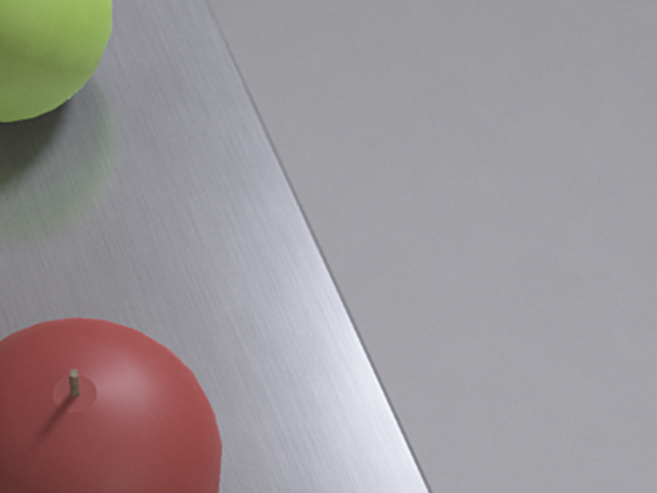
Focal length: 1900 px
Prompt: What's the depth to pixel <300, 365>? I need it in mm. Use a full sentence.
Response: The distance from the camera to pixel <300, 365> is 588 mm.

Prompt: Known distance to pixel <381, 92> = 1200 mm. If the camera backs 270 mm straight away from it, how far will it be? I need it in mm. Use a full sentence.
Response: Going by the figure you gave, it's 1470 mm.

